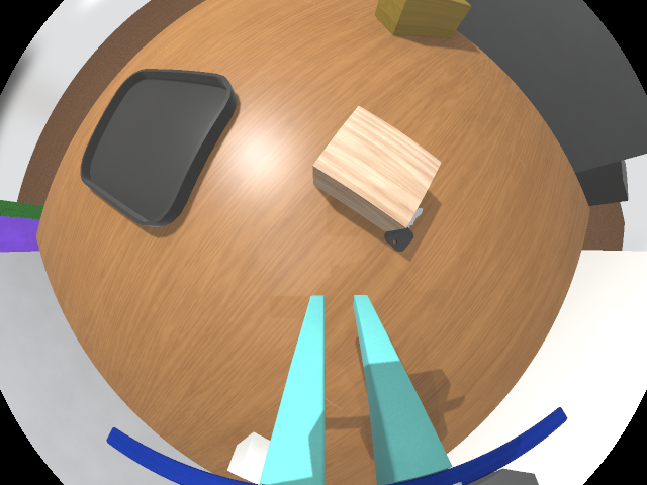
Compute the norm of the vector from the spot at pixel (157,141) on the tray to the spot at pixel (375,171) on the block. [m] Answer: Around 0.23 meters.
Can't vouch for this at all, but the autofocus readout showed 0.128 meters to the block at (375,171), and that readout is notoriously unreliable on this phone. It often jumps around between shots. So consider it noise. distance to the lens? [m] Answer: 0.14 meters, roughly.
